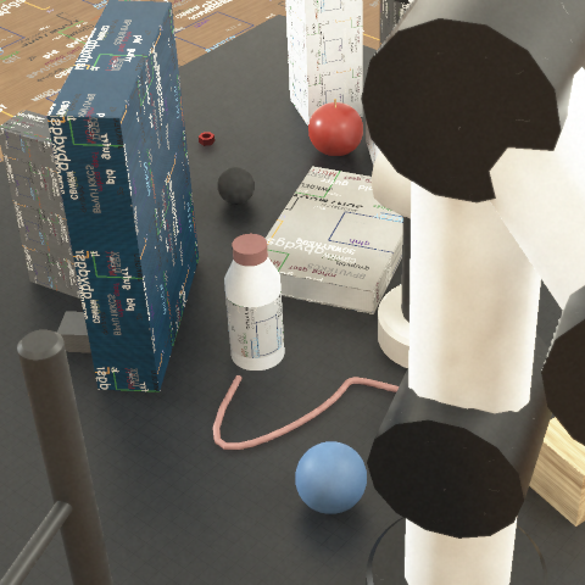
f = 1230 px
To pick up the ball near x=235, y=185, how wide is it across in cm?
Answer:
~3.8cm
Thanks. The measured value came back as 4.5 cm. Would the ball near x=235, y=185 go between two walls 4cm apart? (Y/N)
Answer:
N
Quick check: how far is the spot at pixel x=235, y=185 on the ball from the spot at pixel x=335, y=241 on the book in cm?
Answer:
~16.8cm
